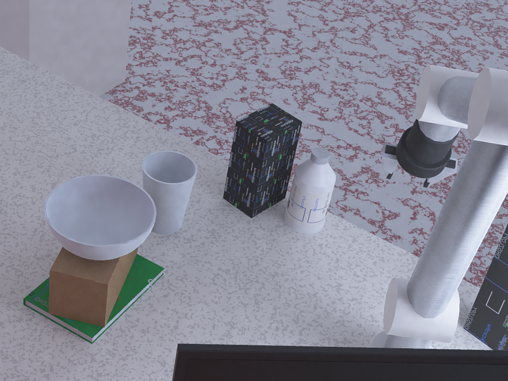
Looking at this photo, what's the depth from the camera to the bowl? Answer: Estimated at 4.4 ft.
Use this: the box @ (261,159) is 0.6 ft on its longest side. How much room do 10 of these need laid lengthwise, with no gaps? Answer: That comes to 6 ft.
